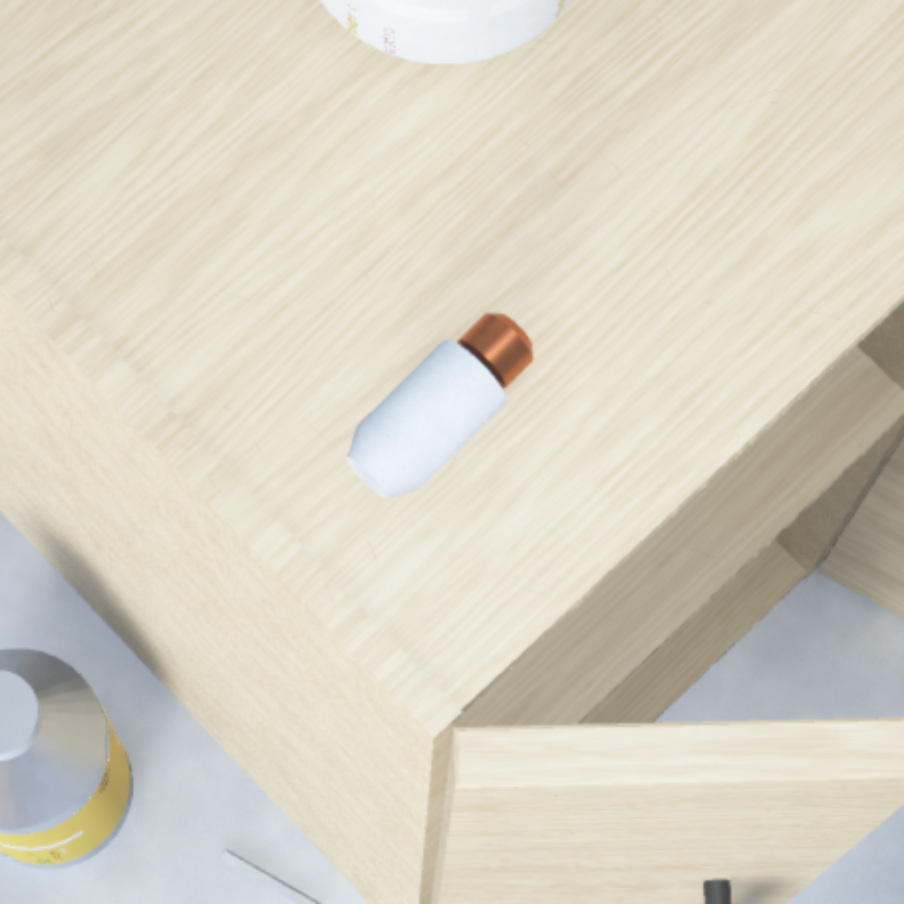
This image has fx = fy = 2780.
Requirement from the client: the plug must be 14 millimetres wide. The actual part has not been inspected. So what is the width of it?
About 20 millimetres.
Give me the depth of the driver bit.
About 1117 millimetres.
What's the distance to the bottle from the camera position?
About 988 millimetres.
